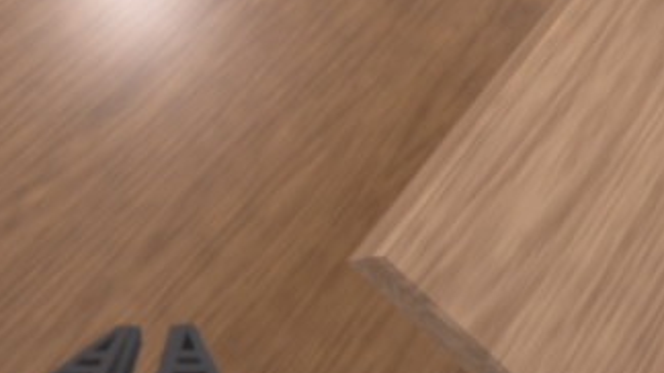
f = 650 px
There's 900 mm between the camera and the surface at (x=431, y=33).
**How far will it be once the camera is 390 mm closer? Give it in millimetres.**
510 mm.

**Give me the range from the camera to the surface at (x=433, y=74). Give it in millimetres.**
889 mm.

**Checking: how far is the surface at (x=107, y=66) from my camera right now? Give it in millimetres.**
762 mm.

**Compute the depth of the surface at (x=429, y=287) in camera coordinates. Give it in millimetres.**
158 mm.

